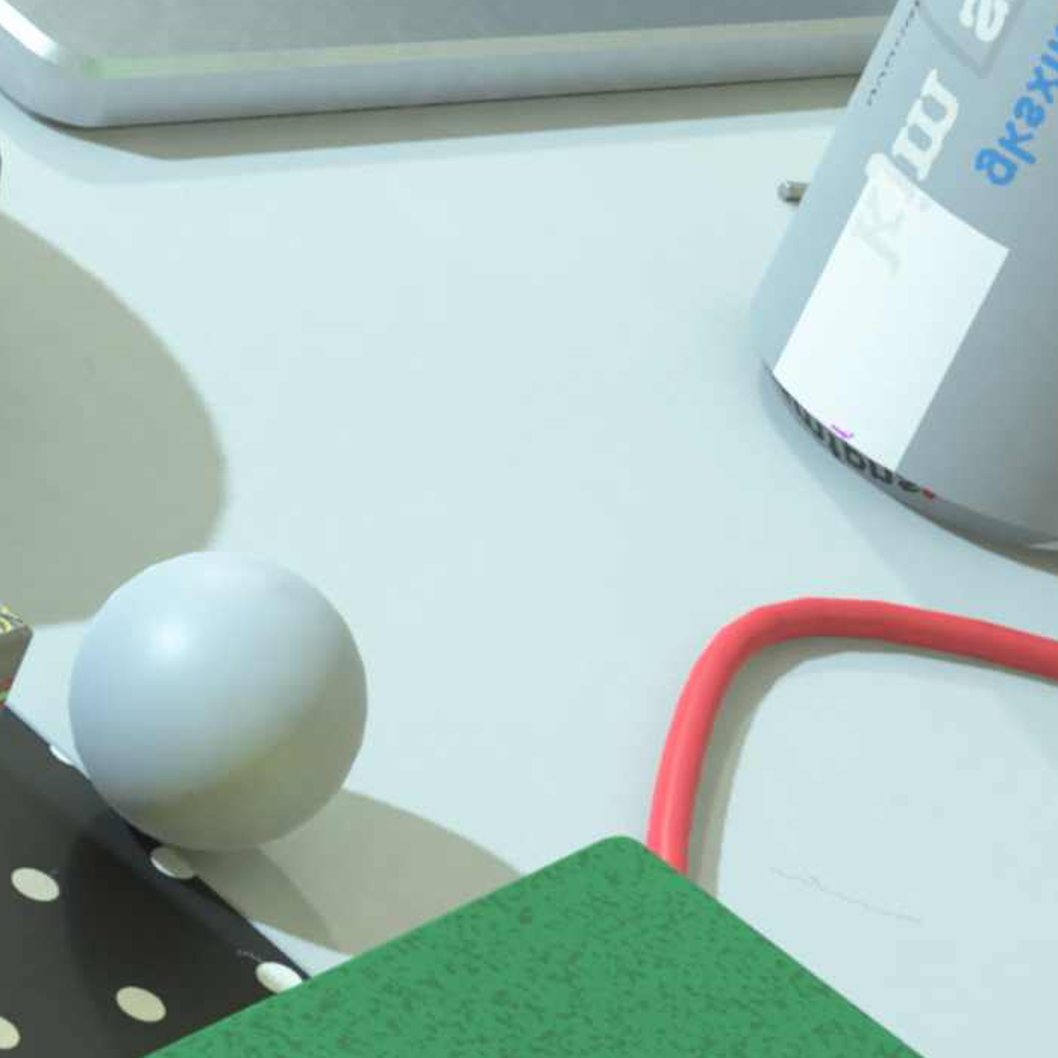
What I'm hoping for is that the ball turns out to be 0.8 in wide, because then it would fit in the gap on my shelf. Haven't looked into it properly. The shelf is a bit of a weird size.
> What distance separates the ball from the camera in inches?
19.8 in
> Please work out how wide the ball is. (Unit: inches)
1.3 in
